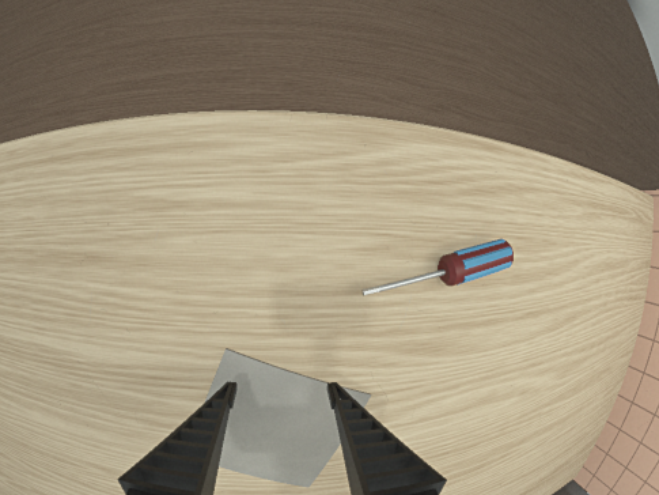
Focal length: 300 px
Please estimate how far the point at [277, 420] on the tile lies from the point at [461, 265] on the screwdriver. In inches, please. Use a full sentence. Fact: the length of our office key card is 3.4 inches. The direct distance between the point at [277, 420] on the tile and the point at [461, 265] on the screwdriver works out to 6.2 inches.
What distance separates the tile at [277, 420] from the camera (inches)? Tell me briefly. The tile at [277, 420] is at a depth of 7 inches.
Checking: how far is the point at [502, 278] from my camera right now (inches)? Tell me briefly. The depth of the point at [502, 278] is 8.1 inches.
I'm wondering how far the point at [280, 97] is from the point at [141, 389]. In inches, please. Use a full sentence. The direct distance between the point at [141, 389] and the point at [280, 97] works out to 36.7 inches.
